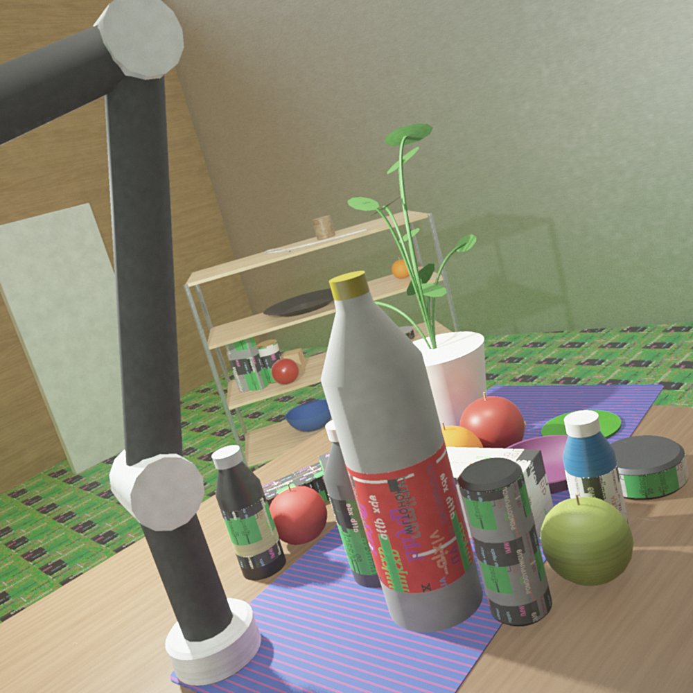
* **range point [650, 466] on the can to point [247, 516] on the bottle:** 16.4 inches
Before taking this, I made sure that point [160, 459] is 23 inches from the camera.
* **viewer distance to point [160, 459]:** 23 inches
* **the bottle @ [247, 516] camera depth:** 29.7 inches
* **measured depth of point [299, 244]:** 85.2 inches
